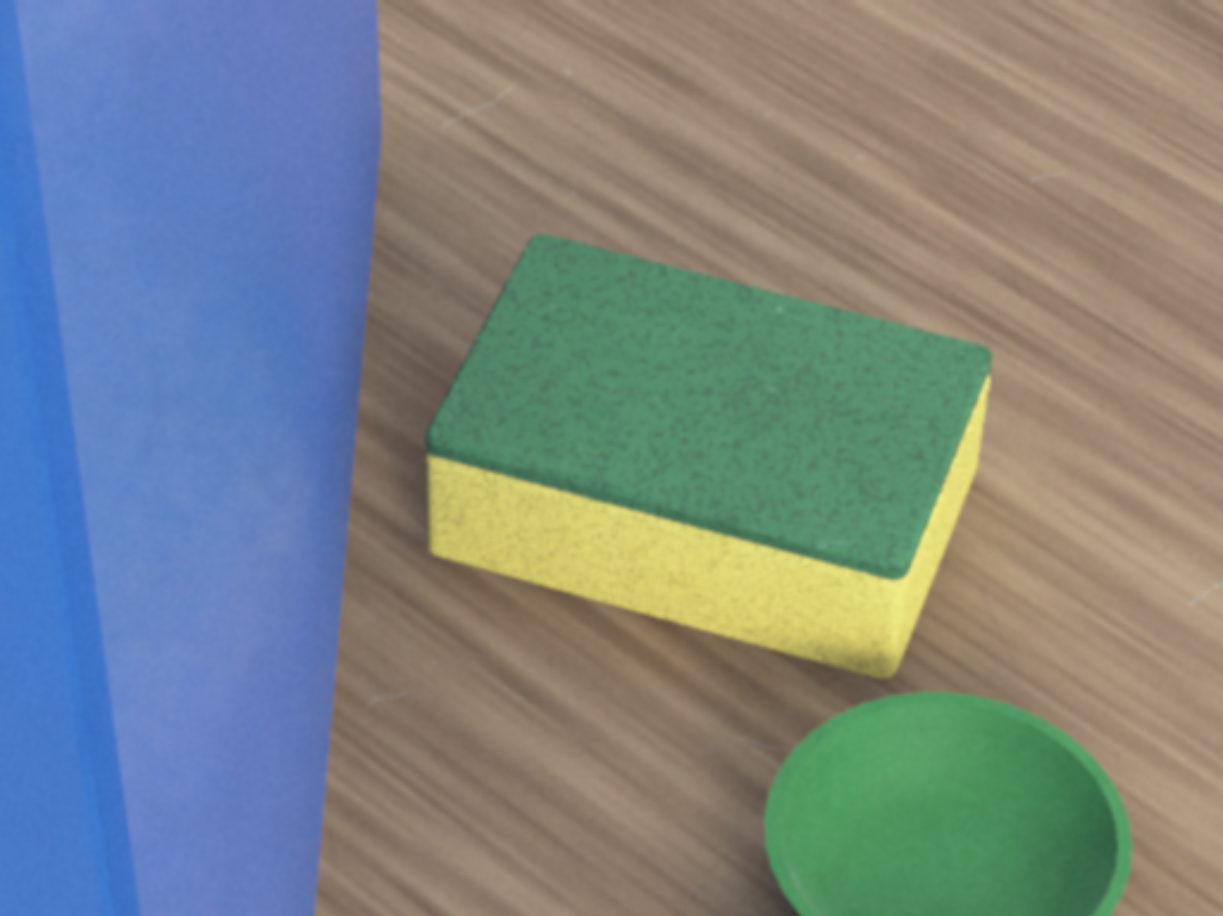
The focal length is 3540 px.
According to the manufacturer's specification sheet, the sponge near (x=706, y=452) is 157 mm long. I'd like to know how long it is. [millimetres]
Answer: 157 mm
